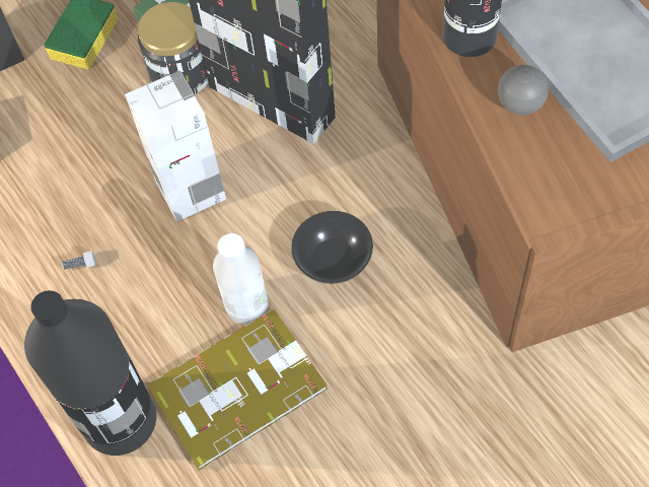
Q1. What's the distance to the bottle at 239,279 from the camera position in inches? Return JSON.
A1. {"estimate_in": 50}

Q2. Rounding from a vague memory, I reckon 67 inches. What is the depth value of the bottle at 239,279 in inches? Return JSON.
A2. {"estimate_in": 50}

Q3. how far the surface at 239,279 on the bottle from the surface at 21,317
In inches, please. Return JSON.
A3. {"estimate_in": 12}

